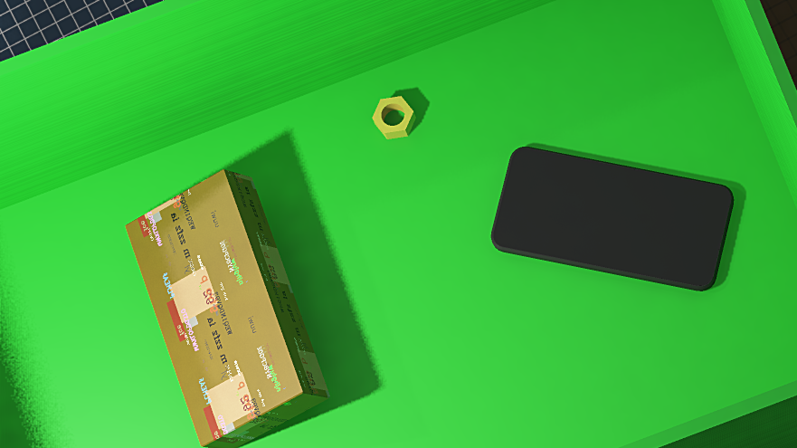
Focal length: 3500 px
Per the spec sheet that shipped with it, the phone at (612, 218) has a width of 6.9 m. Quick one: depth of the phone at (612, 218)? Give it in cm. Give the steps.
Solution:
6.9 m can't be right, so I'll go by the picture.
Actual span ≈ 7.8 cm
Endpoints: (601, 271), (623, 165)
Span in pixels = √((623 - 601)² + (271 - 165)²) = 108 px
Distance = focal length · actual span / span in pixels = 3500 · 7.8 / 108 = 252.8 cm
